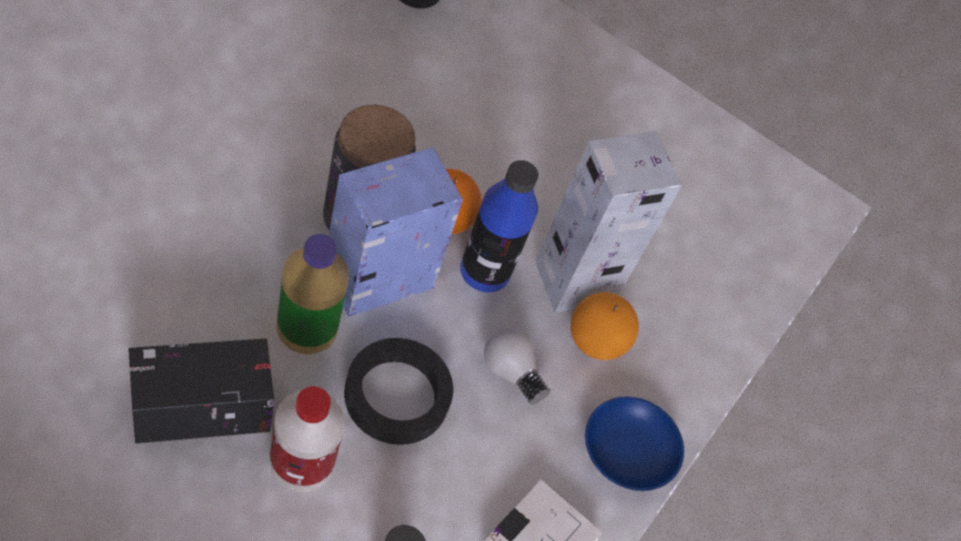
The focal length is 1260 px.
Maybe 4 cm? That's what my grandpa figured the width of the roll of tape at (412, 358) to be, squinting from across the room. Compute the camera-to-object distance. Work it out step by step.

Physical size ≈ 10.4 cm
Edge pixels: (347, 378), (449, 404)
Size in the image = √((449 - 347)² + (404 - 378)²) = 105 px
Distance from the camera = focal length · physical size / size in the image = 1260 · 10.4 / 105 = 124.8 cm
